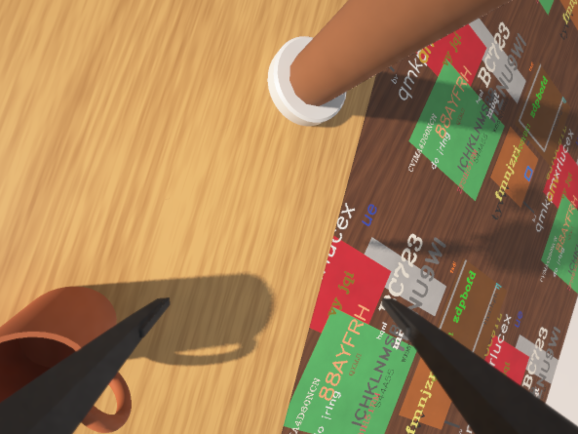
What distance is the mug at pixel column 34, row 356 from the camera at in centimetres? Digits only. 22.9
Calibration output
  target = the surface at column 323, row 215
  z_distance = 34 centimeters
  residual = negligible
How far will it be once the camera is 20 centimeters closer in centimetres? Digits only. 14
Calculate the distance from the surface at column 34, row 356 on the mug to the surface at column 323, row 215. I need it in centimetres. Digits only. 29.2
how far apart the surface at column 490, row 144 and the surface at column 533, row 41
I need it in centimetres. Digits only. 22
